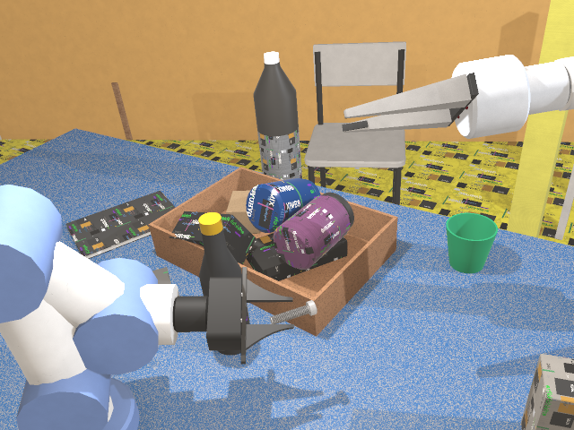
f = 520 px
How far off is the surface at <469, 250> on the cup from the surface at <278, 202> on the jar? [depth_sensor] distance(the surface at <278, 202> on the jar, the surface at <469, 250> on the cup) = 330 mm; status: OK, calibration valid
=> 330 mm
